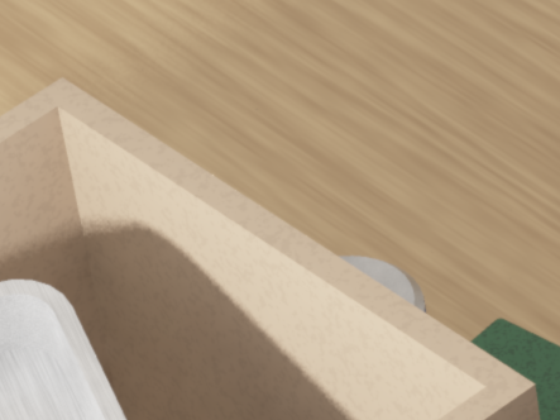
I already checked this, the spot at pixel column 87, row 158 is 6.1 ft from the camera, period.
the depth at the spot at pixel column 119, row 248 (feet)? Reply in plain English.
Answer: The depth of the spot at pixel column 119, row 248 is 6.2 ft.
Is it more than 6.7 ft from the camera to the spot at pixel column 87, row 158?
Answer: No
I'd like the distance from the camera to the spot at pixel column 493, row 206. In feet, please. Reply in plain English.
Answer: The distance between the lens and the spot at pixel column 493, row 206 is 6.7 ft.
